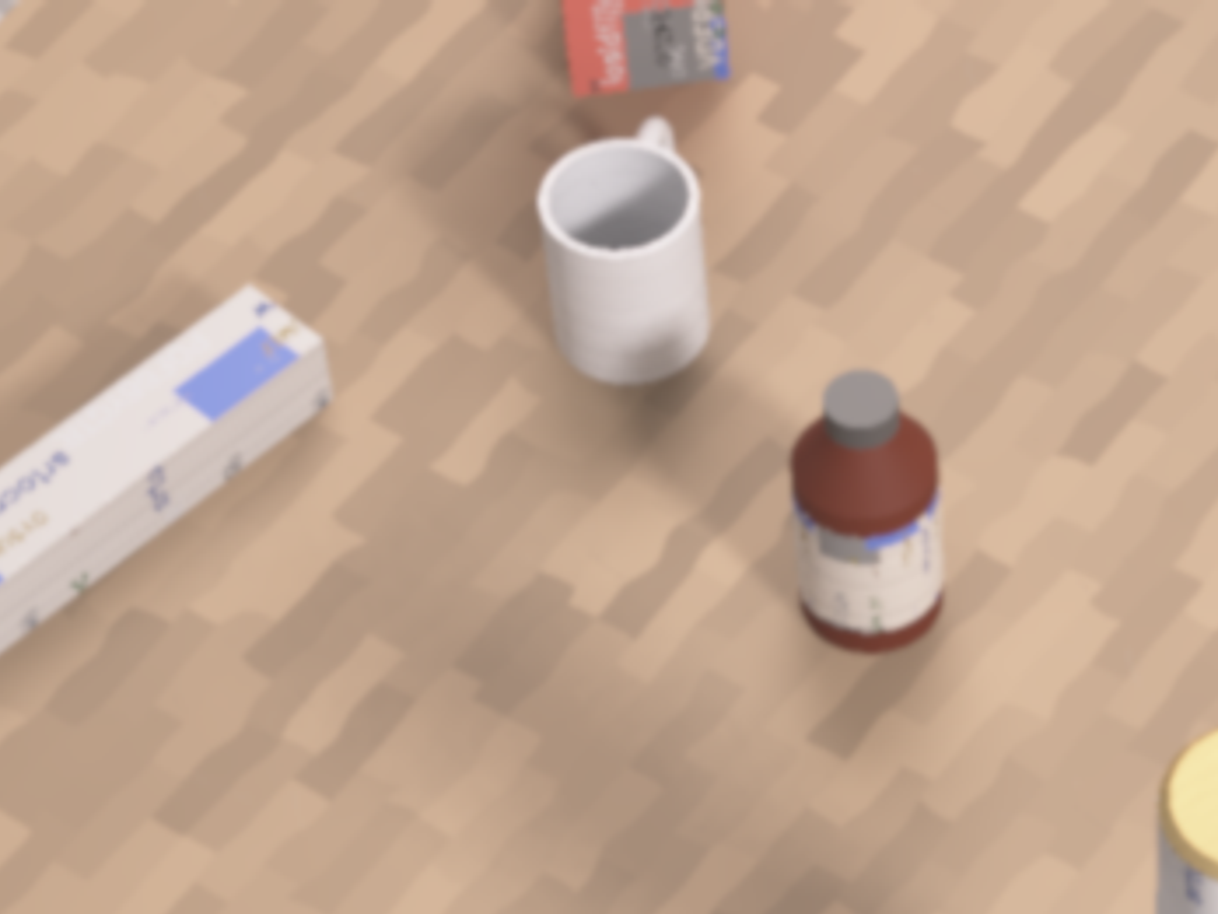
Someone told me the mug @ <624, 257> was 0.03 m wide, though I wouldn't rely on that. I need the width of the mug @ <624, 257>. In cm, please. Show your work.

Depth ≈ 220.4 cm
Endpoints: (547, 263), (700, 244)
Size in the image = √((700 - 547)² + (263 - 244)²) = 154 px
Focal length ≈ 5330 px
Actual size = depth · size in the image / focal length = 220.4 · 154 / 5330 = 6.4 cm
